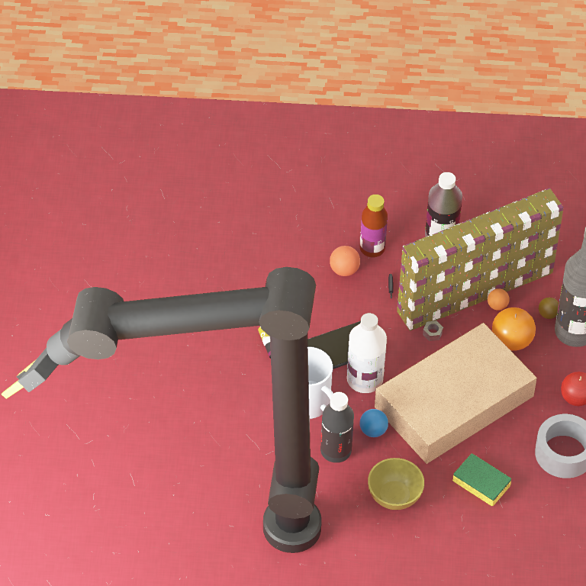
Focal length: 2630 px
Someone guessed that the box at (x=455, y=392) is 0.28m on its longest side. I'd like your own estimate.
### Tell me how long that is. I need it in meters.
About 0.26m.

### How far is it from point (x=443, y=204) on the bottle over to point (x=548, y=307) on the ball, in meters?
Estimated: 0.27m.

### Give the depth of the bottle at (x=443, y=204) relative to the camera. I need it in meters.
I'd say 4.88m.

